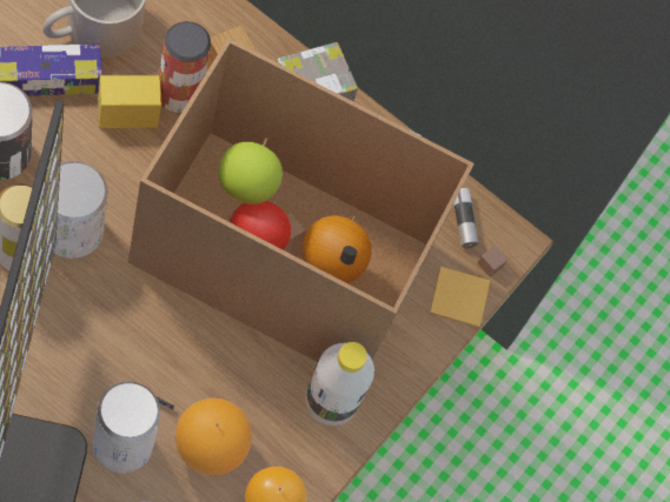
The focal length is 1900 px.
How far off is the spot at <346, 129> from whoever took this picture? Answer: Around 7 feet
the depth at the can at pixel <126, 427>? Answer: Around 6 feet
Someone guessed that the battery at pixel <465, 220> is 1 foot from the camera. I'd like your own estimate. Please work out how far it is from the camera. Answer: Around 7 feet
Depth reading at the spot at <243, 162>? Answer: Around 7 feet
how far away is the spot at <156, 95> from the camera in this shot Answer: Around 7 feet
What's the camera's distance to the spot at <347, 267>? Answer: Around 7 feet
